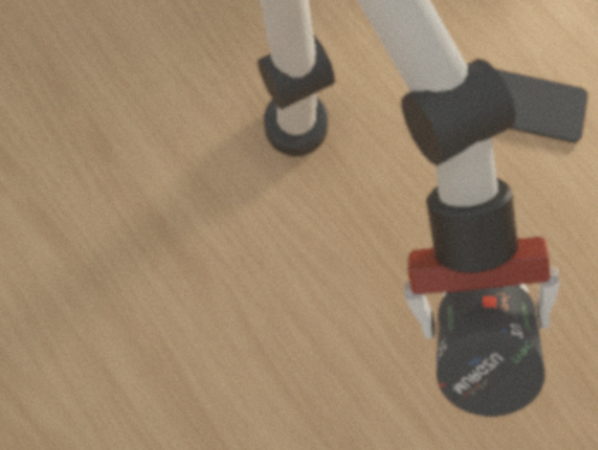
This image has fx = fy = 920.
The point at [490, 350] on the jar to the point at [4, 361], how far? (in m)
About 0.595 metres, straight-line.
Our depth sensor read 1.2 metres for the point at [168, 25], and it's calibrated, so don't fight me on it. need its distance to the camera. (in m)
The camera is 1.2 metres from the point at [168, 25].
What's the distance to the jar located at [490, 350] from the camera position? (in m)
Depth: 0.741 metres.
